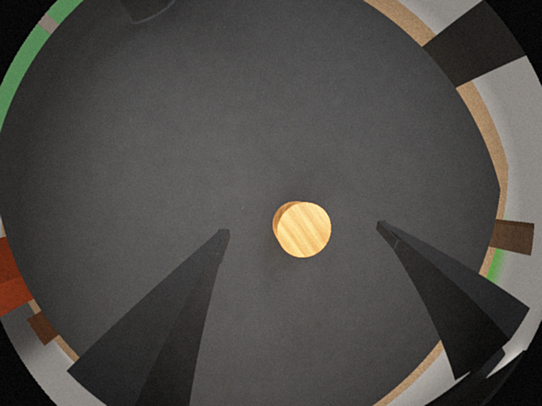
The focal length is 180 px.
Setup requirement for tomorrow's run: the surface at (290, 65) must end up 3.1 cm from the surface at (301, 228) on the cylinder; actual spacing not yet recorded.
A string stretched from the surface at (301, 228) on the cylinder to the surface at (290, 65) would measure 19.2 cm.
